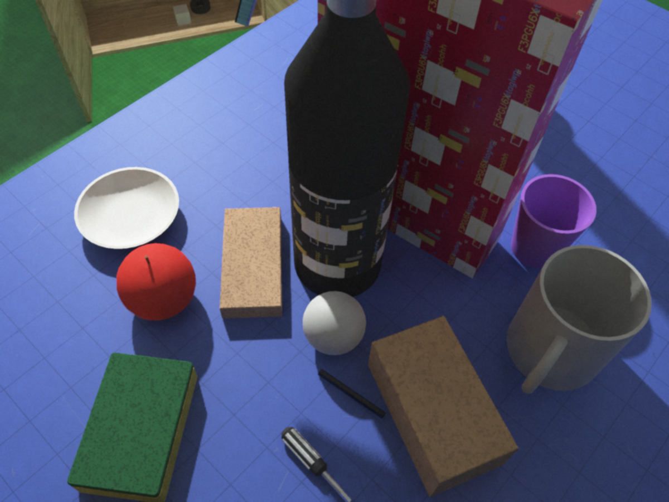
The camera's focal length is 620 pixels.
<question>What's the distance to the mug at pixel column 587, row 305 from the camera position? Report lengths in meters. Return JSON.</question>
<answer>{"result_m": 0.577}</answer>
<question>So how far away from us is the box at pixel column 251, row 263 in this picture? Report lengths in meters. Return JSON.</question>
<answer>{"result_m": 0.6}</answer>
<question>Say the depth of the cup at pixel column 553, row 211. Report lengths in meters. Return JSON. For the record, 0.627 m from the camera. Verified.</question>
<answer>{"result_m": 0.627}</answer>
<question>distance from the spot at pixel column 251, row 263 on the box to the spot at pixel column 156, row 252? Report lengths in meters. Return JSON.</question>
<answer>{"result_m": 0.091}</answer>
